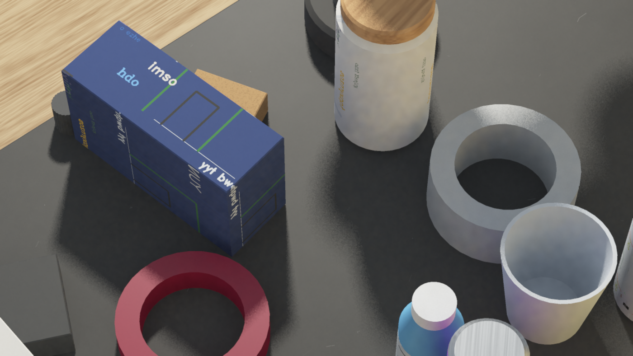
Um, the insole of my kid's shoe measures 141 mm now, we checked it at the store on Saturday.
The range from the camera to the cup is 1295 mm.
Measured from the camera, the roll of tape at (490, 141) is 1343 mm away.
